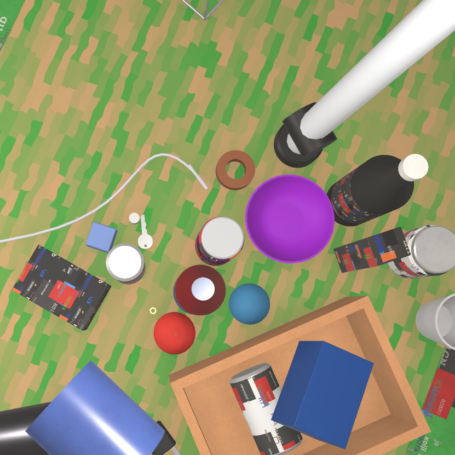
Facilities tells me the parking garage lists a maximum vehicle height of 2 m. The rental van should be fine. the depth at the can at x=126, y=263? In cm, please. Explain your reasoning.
True size ≈ 5.7 cm
Edges: (111, 248), (141, 278)
Size in pixels = √((141 - 111)² + (278 - 248)²) = 42 px
Focal length ≈ 740 px
Distance from the camera = focal length · true size / size in pixels = 740 · 5.7 / 42 = 100.4 cm
